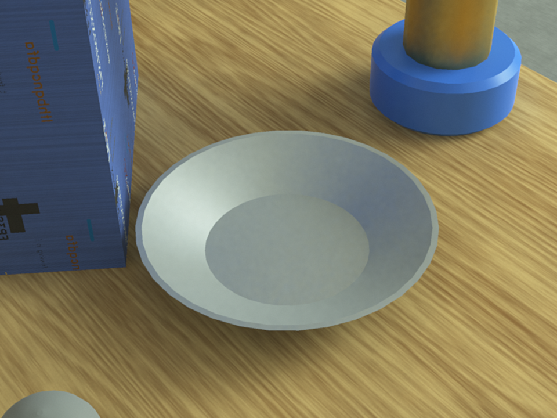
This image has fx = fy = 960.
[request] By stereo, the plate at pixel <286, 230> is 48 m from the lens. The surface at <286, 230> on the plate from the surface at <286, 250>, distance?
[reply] 1.4 centimetres
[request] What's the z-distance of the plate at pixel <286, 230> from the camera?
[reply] That 48 m doesn't fit this picture. I'd estimate 47.7 centimetres.
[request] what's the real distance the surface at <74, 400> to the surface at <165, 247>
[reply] 11.3 centimetres
